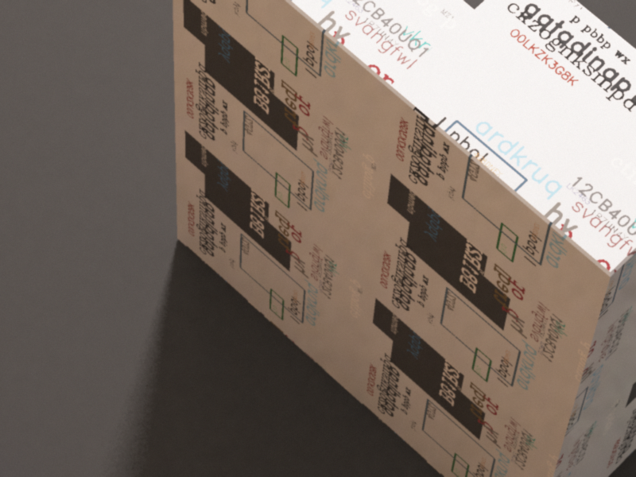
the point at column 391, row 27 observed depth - 31.7 inches
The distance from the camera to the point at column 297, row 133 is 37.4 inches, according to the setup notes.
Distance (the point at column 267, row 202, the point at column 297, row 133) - 2.6 inches
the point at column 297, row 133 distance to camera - 37.4 inches
